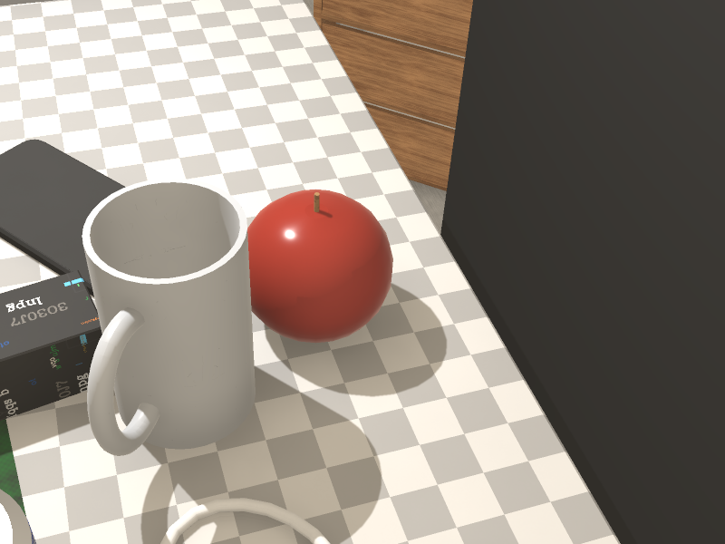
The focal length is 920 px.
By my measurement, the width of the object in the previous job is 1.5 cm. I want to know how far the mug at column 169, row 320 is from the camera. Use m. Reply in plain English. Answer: The camera is separated from the mug at column 169, row 320 by 0.367 m.
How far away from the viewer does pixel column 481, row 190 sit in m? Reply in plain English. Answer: In camera coordinates, pixel column 481, row 190 has a depth of 0.926 m.
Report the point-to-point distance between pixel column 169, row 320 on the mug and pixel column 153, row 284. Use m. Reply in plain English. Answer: The segment joining pixel column 169, row 320 on the mug and pixel column 153, row 284 has a length of 0.021 m.
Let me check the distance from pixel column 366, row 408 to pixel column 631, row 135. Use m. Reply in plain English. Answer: The segment joining pixel column 366, row 408 and pixel column 631, row 135 has a length of 0.324 m.
